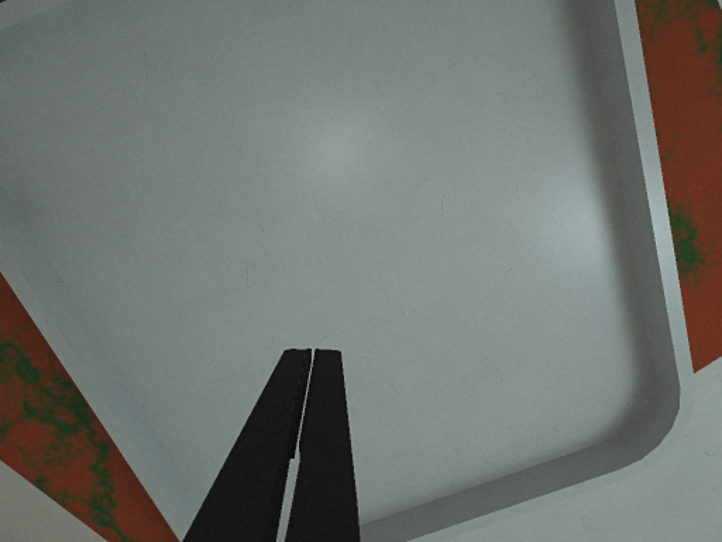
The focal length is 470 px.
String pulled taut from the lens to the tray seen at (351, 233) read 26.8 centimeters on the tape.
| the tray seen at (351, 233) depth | 26.8 centimeters. |
